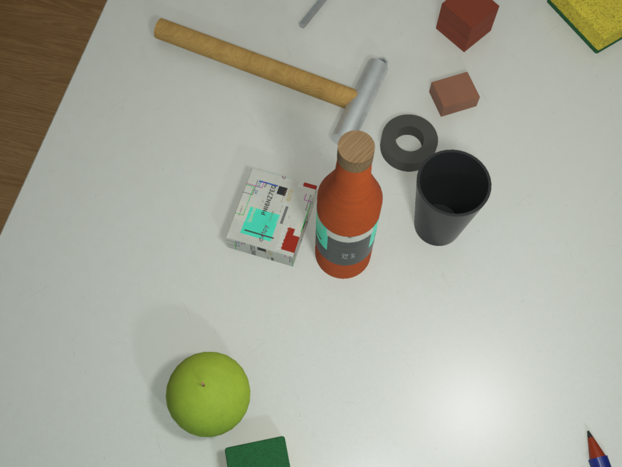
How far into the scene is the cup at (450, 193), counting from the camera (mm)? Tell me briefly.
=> Roughly 831 mm from the viewpoint.
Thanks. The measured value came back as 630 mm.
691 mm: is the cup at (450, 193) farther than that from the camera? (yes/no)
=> no
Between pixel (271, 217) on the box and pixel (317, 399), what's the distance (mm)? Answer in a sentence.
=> I get 147 mm.
